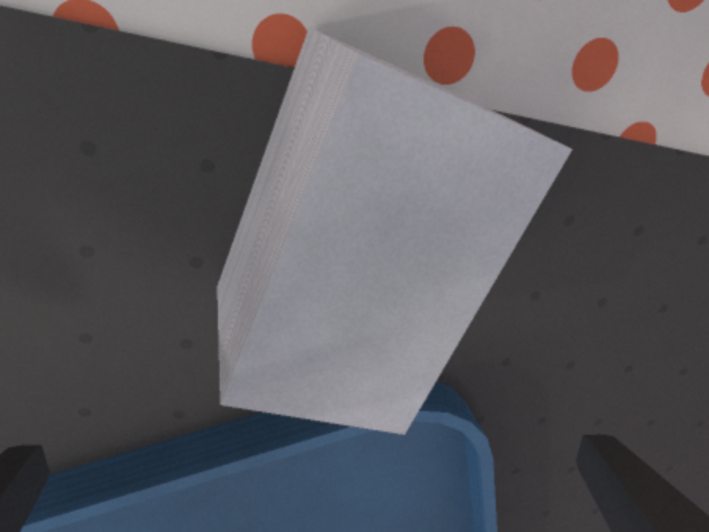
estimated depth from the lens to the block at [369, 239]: 9.3 centimetres.
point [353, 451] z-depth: 17.8 centimetres.
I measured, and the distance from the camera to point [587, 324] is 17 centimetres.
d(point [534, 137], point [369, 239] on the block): 3.1 centimetres.
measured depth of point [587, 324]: 17 centimetres.
